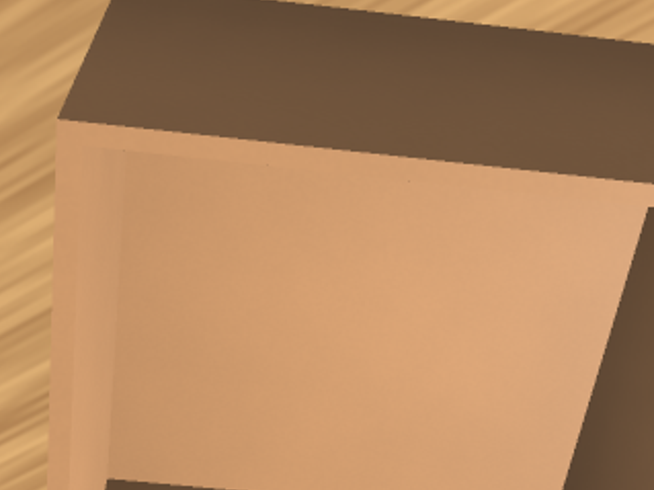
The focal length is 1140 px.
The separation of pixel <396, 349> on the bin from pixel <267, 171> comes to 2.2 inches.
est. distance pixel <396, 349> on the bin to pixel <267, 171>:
2.2 inches
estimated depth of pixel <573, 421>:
11.2 inches
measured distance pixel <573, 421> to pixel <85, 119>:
6.4 inches
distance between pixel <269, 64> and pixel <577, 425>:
5.3 inches
